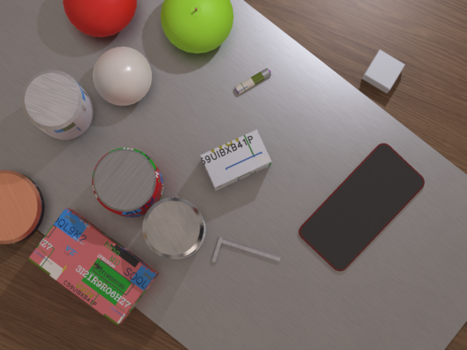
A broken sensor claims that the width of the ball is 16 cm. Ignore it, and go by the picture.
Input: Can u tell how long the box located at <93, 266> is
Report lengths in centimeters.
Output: Around 13 cm
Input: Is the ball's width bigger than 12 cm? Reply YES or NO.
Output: NO
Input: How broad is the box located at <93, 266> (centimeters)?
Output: Around 7 cm
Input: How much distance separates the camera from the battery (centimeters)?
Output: Around 157 cm
